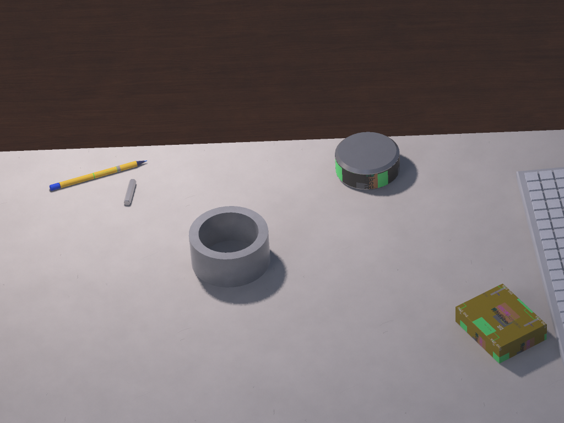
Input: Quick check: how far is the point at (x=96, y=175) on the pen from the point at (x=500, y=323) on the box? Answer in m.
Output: 0.61
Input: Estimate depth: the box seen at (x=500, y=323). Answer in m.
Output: 2.97
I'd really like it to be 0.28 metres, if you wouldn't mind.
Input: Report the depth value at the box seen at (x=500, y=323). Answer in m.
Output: 2.97
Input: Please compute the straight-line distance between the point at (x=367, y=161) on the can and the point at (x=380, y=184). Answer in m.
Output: 0.03
